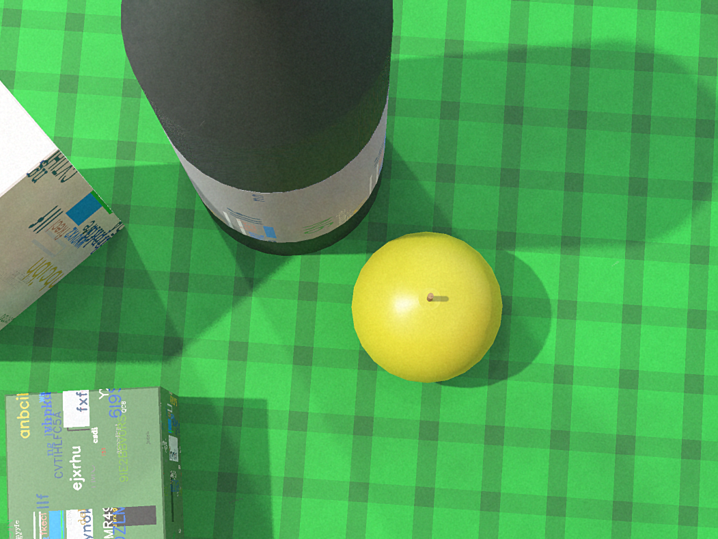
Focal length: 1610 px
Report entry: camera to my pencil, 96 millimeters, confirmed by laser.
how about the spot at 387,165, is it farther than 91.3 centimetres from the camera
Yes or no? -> No
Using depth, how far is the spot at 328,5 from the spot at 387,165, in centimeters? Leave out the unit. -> 26.9
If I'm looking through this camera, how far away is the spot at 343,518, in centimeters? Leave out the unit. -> 72.7
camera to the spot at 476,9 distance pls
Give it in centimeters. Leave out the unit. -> 76
